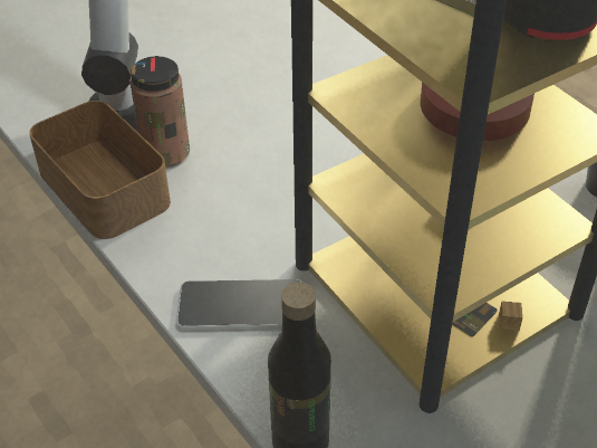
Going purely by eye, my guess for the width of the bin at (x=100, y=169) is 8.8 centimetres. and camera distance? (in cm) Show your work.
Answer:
Physical size: about 13.2 cm
Endpoints: (63, 200), (139, 133)
Apparent size = sqrt((139 - 63)^2 + (200 - 133)^2) = 101 px
Focal length: about 890 px
Depth = focal length * physical size / apparent size = 890 * 13.2 / 101 = 116.3 cm
